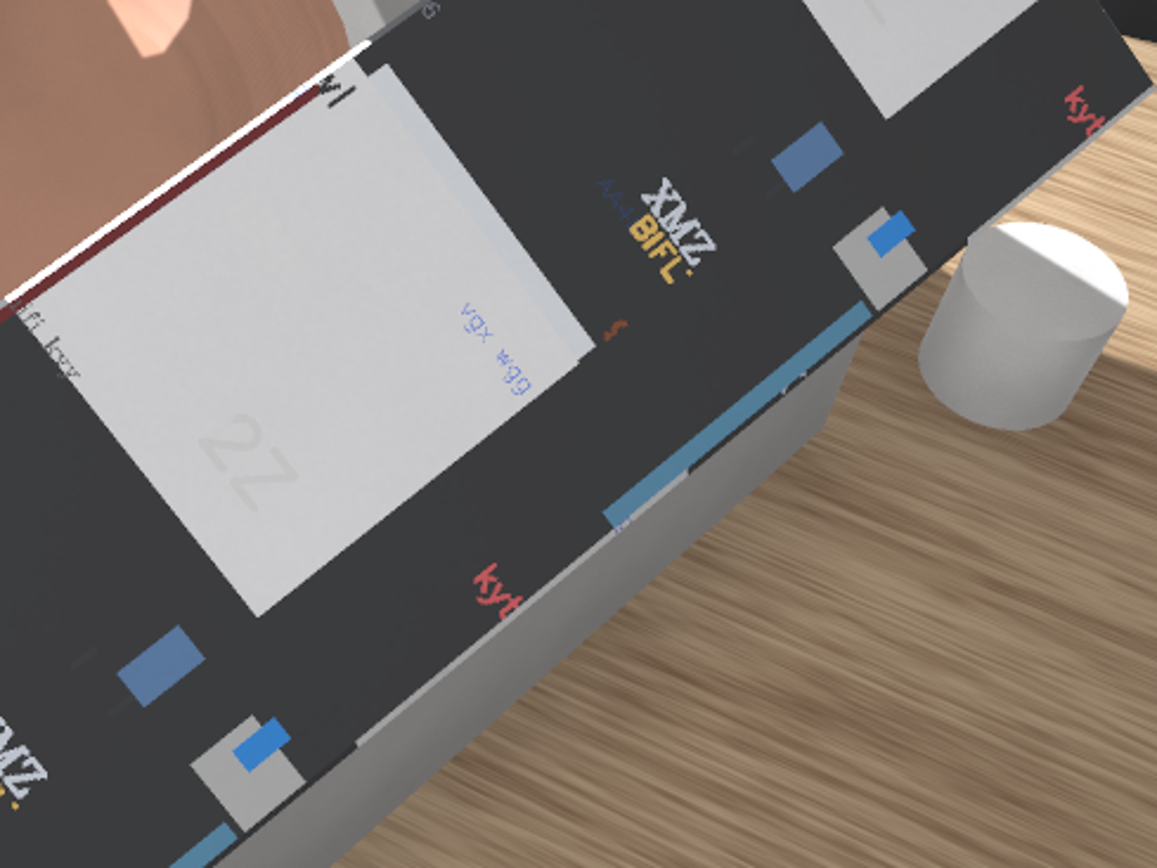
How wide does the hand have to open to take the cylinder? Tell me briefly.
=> roughly 0.041 m
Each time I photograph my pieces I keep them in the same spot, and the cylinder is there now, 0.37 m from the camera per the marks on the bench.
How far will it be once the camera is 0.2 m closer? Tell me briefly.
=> It works out to 0.17 m.
